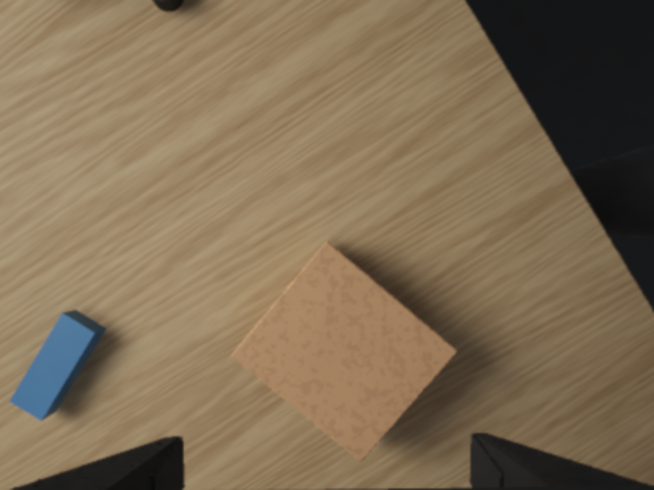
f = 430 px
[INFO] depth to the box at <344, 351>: 237 mm
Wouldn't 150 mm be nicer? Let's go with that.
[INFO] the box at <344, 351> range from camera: 237 mm
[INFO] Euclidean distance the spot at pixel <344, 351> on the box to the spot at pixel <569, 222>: 166 mm
